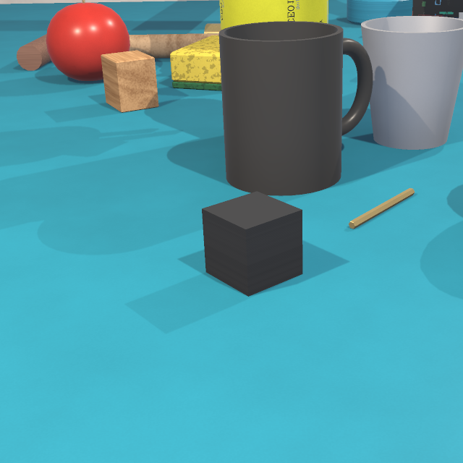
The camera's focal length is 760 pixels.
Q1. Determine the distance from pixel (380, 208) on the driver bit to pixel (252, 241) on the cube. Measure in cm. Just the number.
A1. 11.1

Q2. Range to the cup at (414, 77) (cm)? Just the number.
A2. 48.2

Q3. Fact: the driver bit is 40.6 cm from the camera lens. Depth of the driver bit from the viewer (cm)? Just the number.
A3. 40.6

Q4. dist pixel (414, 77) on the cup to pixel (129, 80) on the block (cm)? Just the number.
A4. 24.3

